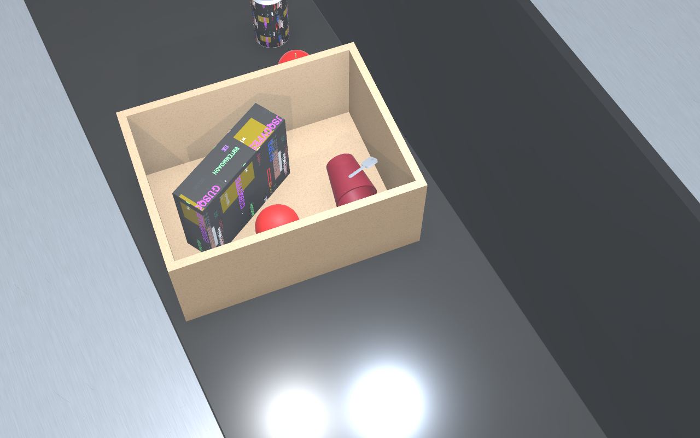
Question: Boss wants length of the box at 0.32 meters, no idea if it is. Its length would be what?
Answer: 0.24 meters

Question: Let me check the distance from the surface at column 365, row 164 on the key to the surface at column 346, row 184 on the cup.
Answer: 0.05 meters

